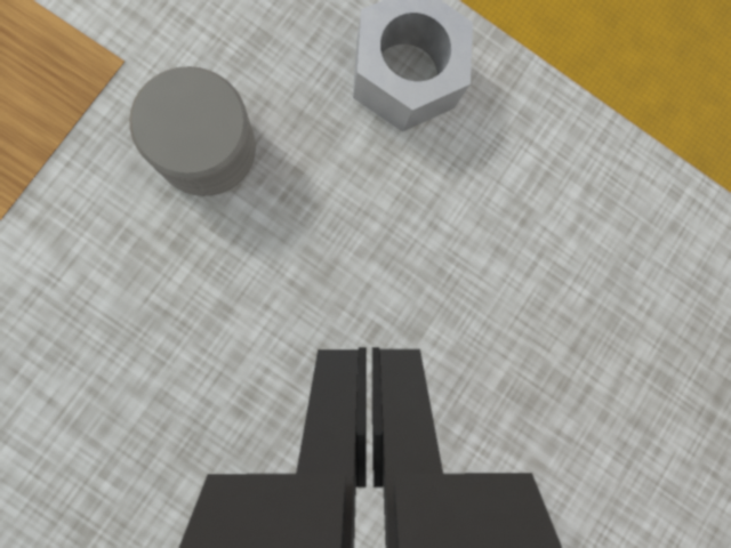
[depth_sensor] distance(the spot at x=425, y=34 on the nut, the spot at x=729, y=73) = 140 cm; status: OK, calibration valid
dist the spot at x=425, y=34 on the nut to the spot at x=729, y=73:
140 cm
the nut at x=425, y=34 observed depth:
16.5 cm
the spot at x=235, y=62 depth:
16.7 cm
